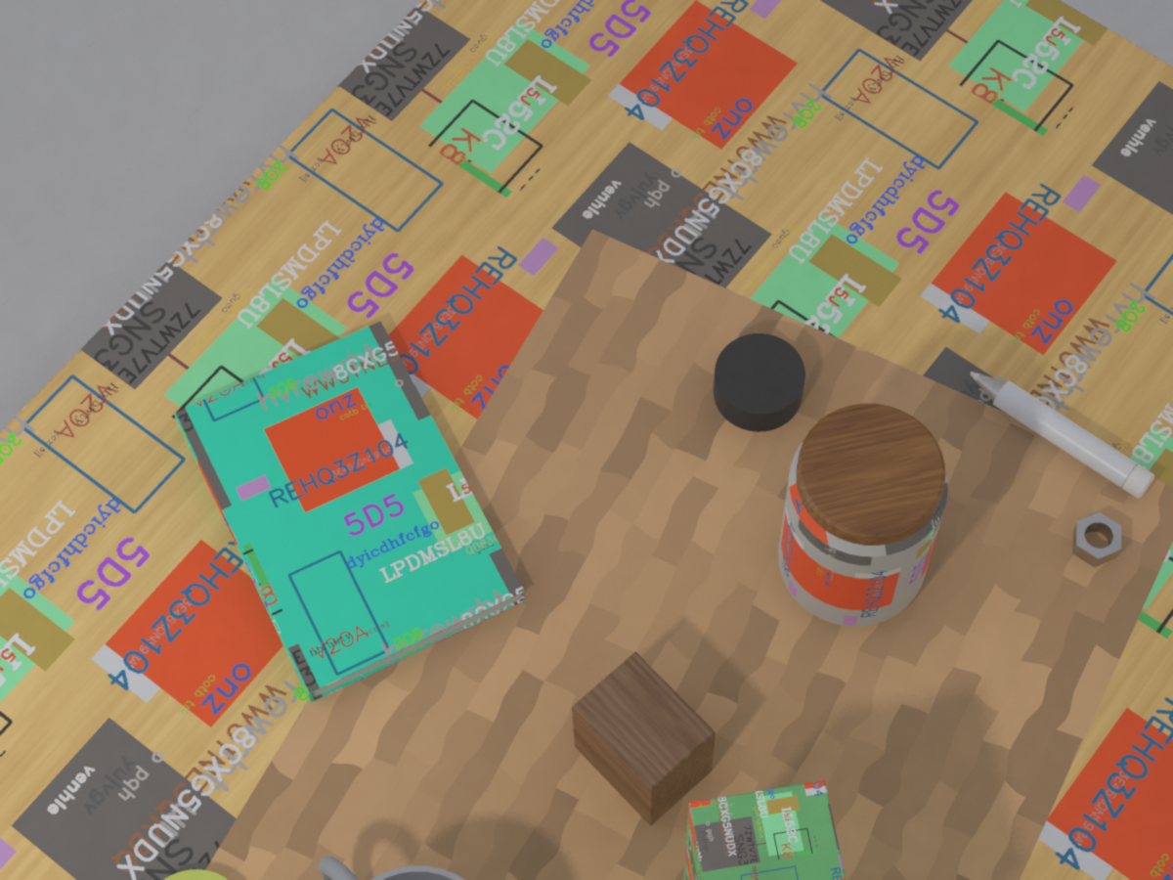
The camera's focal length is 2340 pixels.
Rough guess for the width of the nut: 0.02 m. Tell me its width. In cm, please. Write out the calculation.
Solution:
Depth ~ 135.4 cm
Edge pixels: (1073, 539), (1120, 539)
Size in the image = 1120 - 1073 = 47 px
True size = depth * size in the image / focal length = 135.4 * 47 / 2340 = 2.7 cm
